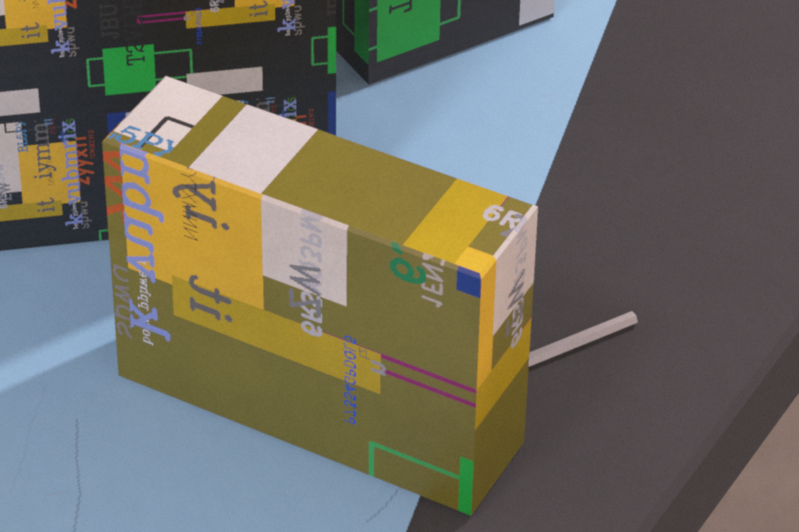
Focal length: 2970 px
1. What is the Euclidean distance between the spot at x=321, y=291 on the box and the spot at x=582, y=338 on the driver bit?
about 8.6 cm
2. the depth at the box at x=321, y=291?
about 63.2 cm
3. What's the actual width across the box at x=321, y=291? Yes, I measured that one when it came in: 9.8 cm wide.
9.8 cm
